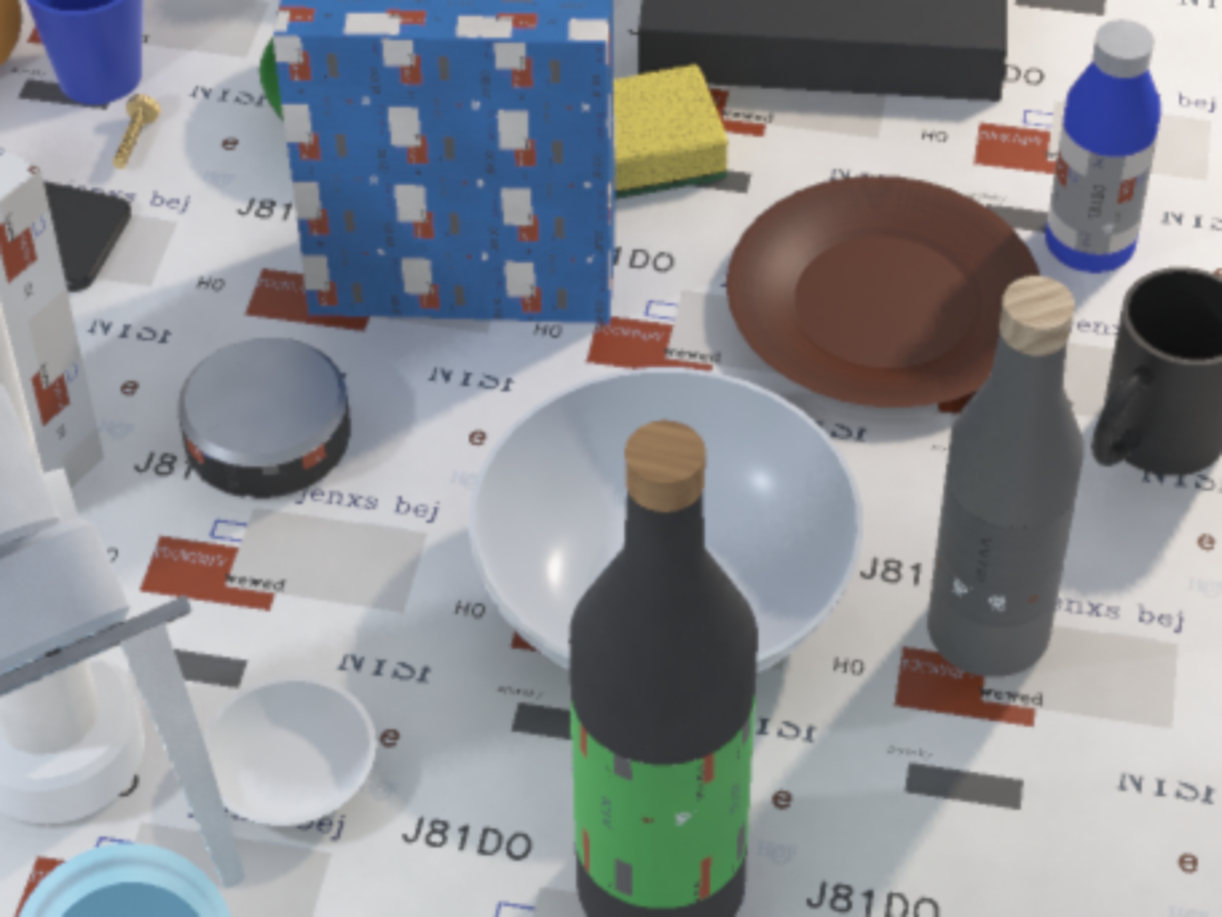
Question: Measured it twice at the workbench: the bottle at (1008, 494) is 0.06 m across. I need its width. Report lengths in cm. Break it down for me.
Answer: Real size ≈ 6.0 cm (given)
No estimate is needed, so the answer is 6.0 cm.
